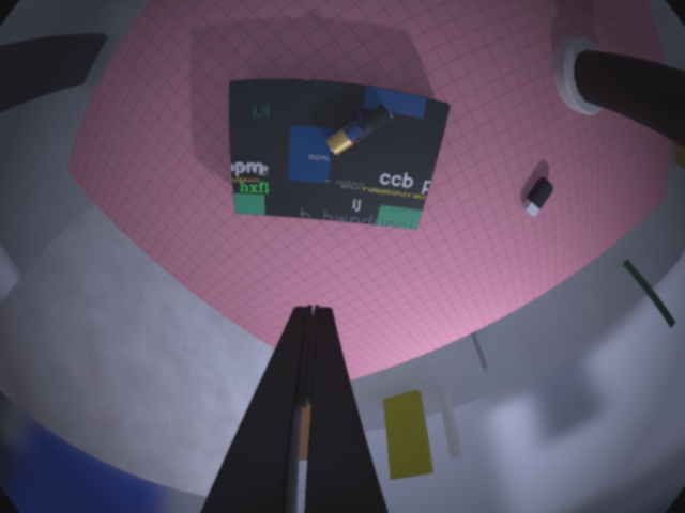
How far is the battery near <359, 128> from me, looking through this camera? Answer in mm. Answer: 164 millimeters
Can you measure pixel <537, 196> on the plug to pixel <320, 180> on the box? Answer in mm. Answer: 242 millimeters
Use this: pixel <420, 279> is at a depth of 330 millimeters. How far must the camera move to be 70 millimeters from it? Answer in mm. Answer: 260 millimeters
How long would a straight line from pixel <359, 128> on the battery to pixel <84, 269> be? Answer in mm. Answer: 577 millimeters
